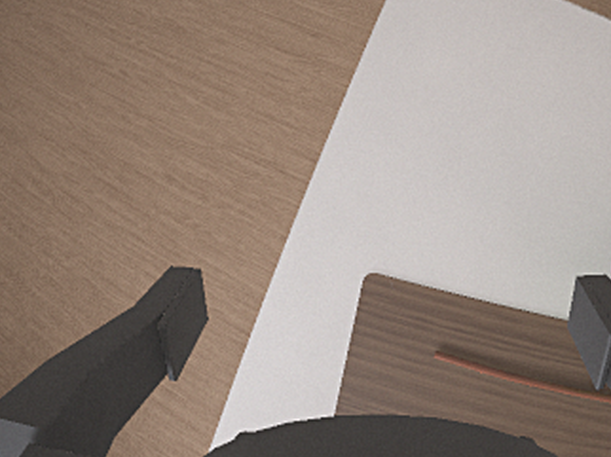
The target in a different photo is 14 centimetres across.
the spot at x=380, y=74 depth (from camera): 39.7 centimetres
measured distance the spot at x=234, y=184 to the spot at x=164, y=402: 64.5 centimetres
